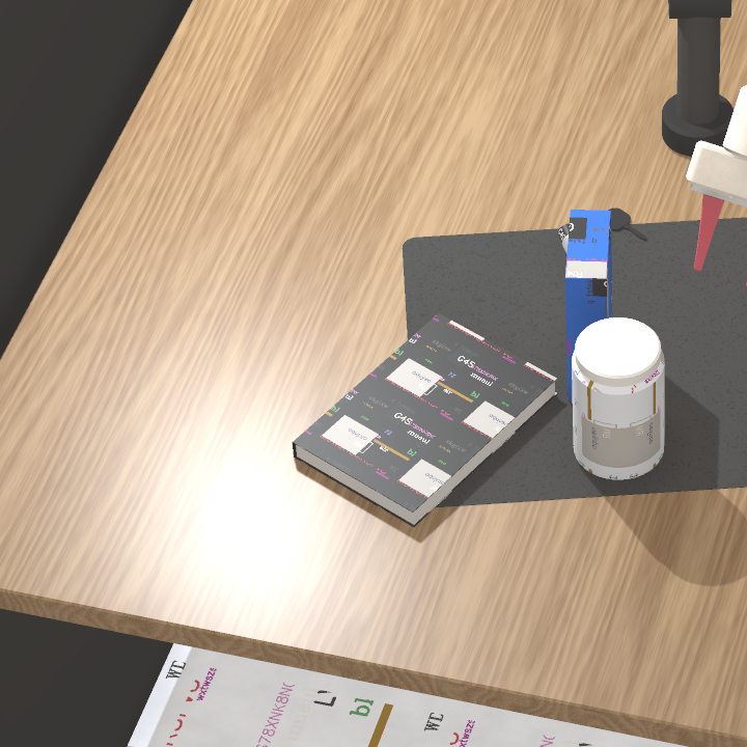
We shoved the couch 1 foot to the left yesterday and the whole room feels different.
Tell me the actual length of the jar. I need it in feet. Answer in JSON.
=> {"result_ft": 0.5}
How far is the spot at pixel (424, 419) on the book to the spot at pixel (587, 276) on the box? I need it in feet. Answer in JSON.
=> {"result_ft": 0.7}
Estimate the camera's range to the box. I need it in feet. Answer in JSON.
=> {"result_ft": 11}
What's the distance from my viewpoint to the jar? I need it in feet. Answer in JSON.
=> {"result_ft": 10.8}
